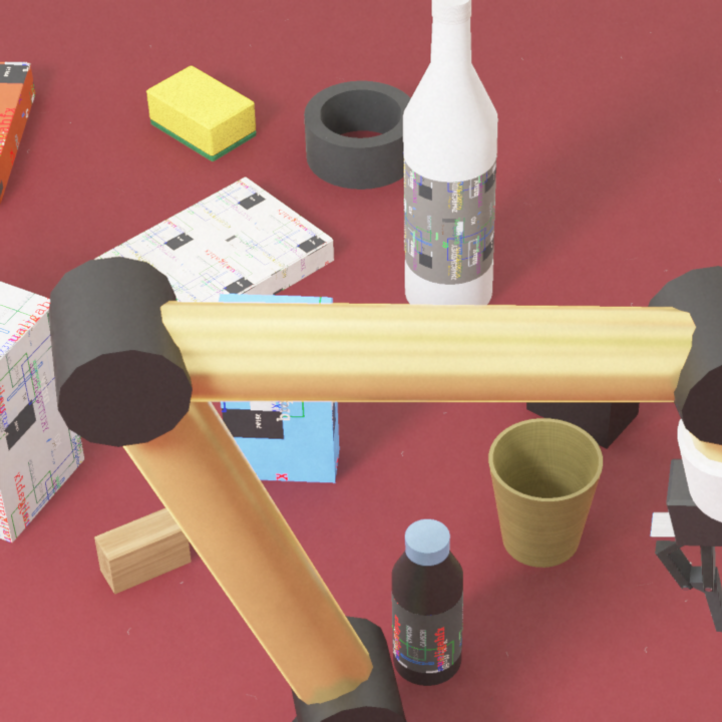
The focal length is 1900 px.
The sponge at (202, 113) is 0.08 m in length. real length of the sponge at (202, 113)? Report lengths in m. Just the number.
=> 0.08
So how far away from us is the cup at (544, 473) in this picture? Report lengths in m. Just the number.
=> 1.15
